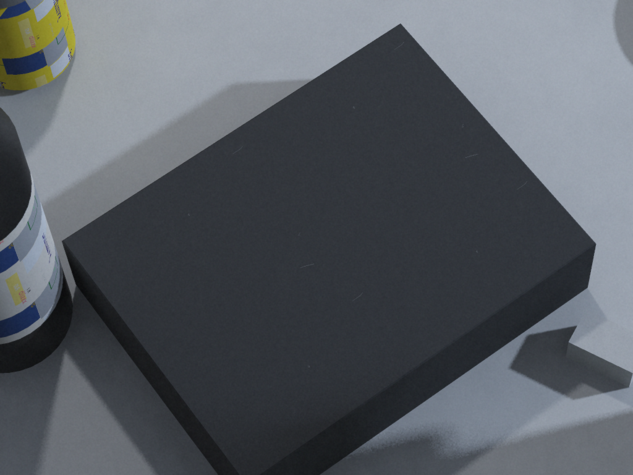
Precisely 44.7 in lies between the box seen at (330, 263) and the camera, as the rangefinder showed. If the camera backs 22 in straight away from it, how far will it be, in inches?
66.7 in
